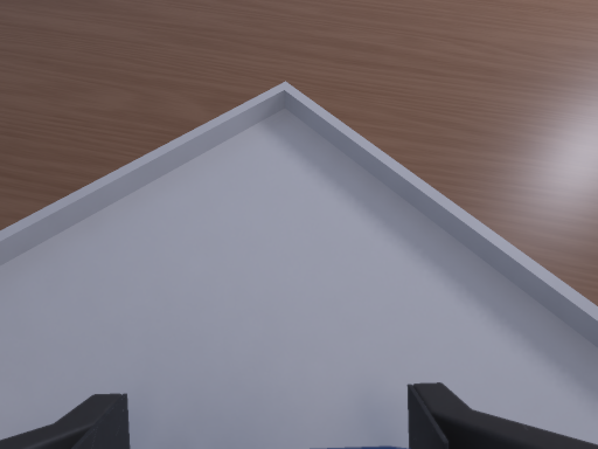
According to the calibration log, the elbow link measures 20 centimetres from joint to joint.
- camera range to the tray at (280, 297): 17.1 centimetres.
